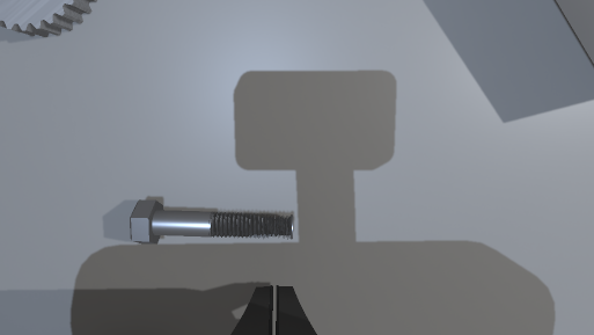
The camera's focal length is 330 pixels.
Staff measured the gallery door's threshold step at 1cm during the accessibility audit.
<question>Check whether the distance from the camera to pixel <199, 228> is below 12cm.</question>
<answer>Yep</answer>
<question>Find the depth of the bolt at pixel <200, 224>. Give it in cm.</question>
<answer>10</answer>
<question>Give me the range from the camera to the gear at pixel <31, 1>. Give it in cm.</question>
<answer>8</answer>
